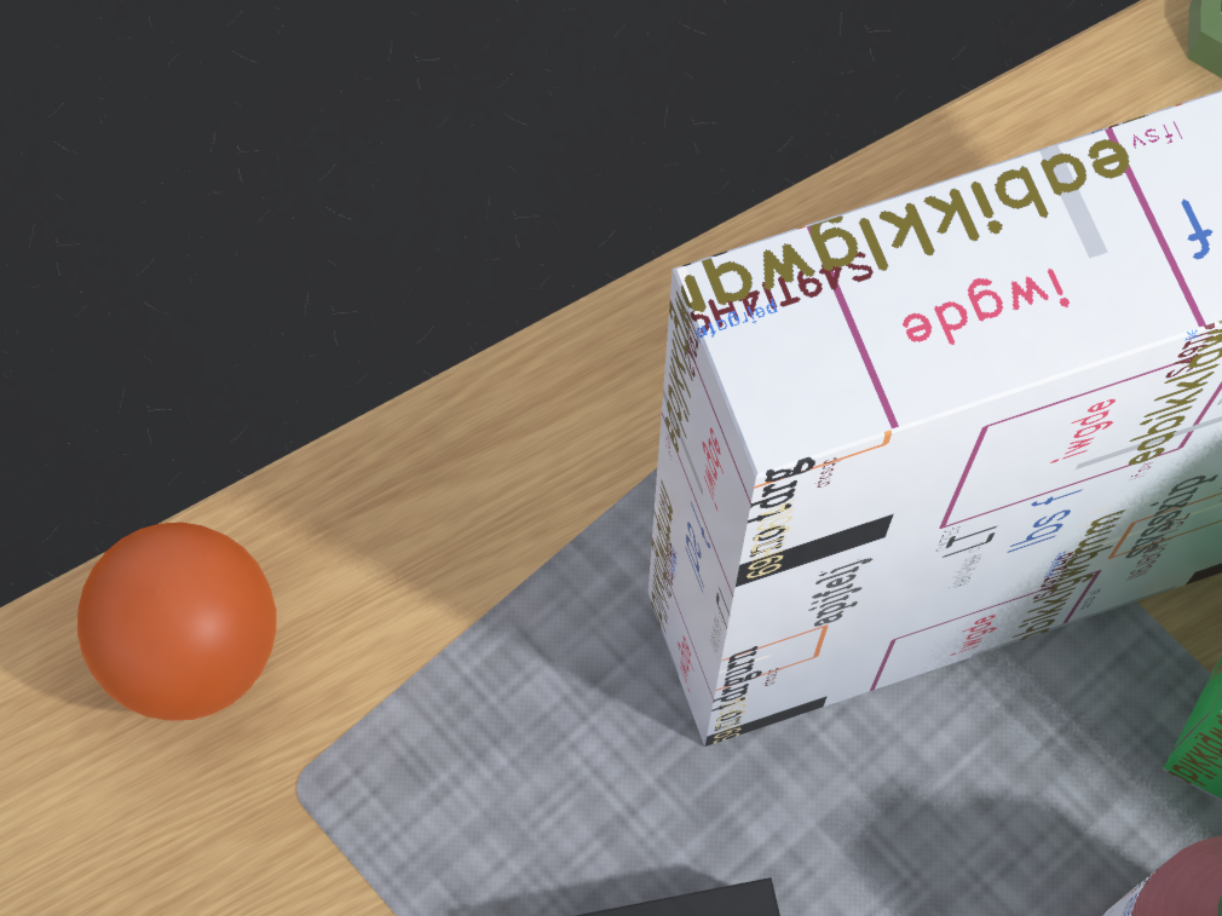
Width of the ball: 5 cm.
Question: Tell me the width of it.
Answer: 5 cm

